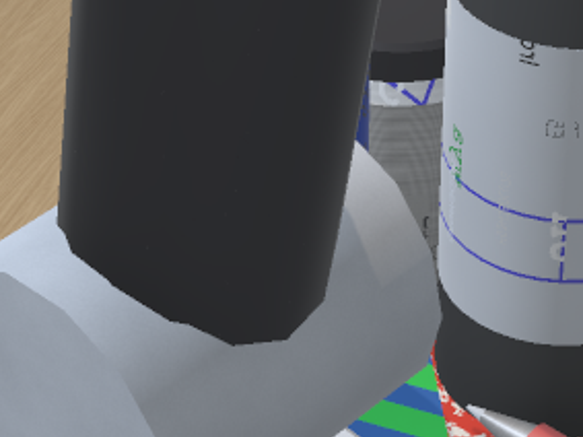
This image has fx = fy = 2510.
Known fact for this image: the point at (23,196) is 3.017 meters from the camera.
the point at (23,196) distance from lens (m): 3.017
